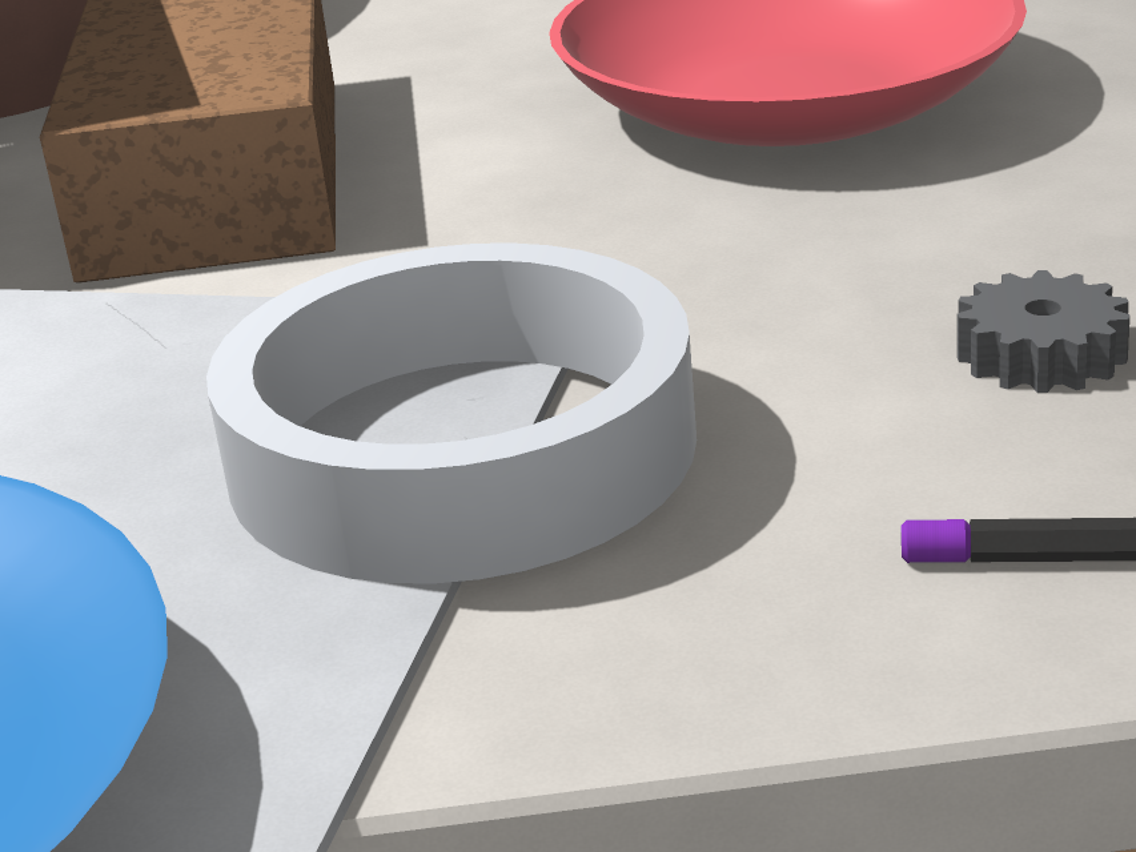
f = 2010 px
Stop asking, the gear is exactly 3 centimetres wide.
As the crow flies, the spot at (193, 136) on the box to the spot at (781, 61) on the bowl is 16 centimetres.
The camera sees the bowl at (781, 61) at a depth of 50 centimetres.
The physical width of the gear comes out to 3 centimetres.
